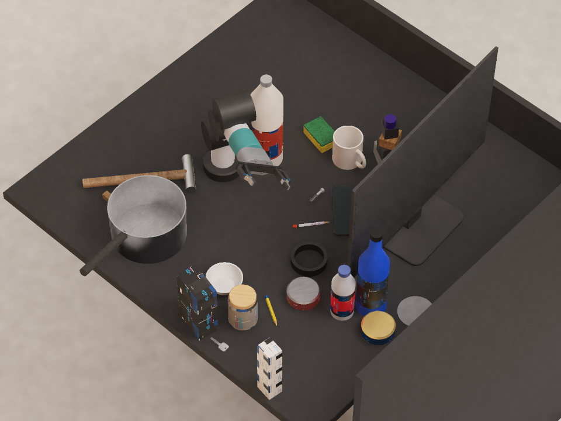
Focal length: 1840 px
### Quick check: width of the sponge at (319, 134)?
0.06 m.

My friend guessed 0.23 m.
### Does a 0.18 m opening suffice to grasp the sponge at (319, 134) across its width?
Yes.

